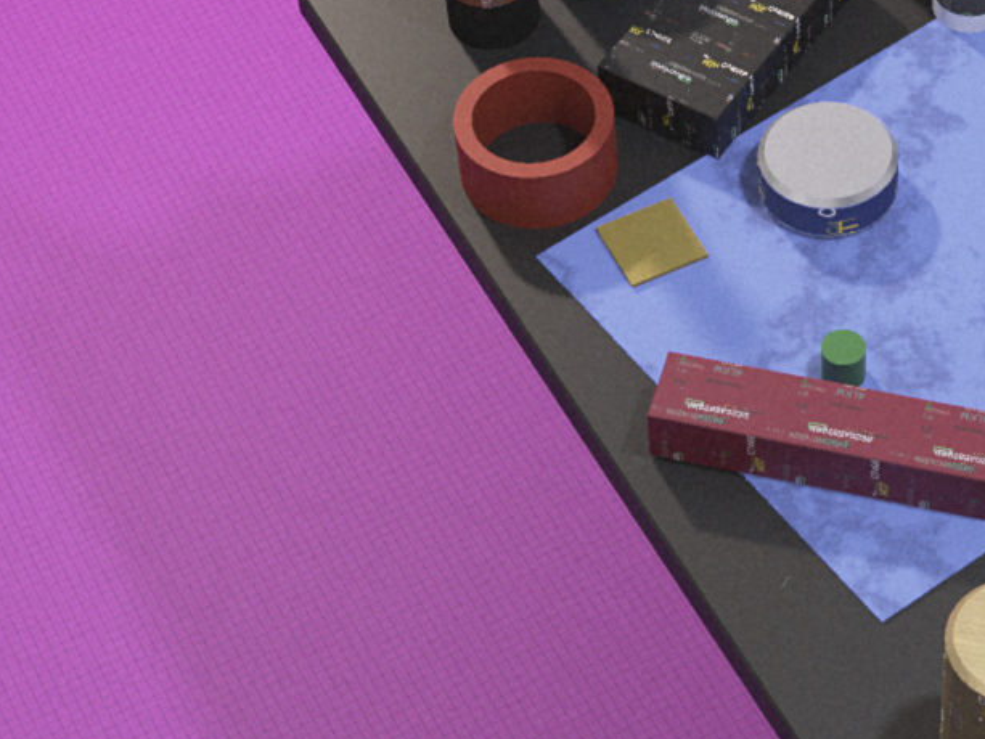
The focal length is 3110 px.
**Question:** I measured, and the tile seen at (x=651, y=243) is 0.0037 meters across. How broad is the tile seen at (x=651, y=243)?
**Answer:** About 0.05 meters, going by the photo. Is 0.0037 meters a typo?

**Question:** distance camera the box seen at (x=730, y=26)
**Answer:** Roughly 1.95 meters.

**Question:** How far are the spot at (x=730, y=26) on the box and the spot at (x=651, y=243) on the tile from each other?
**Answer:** Roughly 0.16 meters.

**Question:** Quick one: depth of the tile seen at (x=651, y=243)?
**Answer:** Roughly 1.88 meters.

